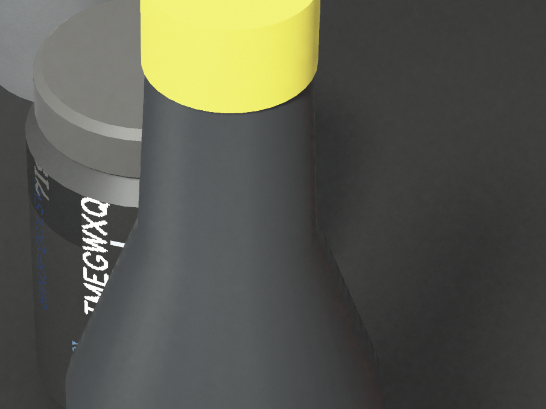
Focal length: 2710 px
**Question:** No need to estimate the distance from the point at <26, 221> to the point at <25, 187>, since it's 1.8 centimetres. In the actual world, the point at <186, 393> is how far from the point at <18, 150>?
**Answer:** 36.4 centimetres

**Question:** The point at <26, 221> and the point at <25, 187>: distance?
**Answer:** That's given as 1.8 centimetres.

